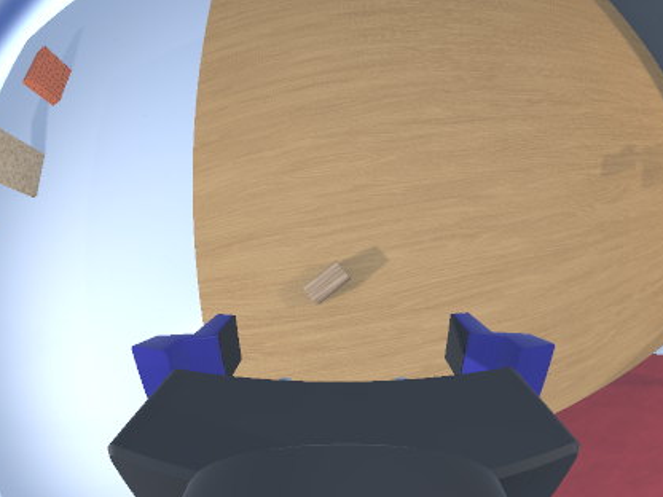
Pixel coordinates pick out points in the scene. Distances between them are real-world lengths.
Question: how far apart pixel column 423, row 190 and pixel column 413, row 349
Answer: 19.9 cm

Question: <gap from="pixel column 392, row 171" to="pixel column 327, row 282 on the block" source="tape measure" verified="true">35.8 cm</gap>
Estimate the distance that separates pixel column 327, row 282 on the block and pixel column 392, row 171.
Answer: 35.8 cm

